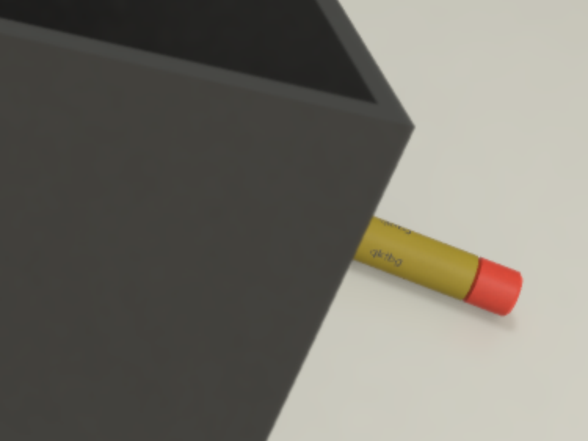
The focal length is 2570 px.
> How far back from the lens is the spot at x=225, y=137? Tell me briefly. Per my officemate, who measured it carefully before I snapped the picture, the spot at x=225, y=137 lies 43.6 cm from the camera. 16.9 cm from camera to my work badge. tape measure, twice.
That's given as 43.6 cm.
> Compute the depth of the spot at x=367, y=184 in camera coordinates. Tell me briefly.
That's 45 cm.
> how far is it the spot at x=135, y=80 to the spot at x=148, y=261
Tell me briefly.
It comes to 3.7 cm.
